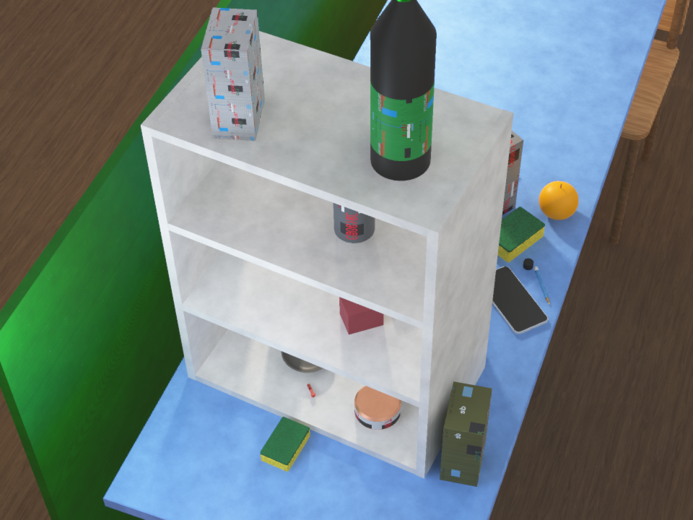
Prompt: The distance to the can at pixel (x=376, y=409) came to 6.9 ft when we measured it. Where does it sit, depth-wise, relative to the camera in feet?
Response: 6.9 ft.

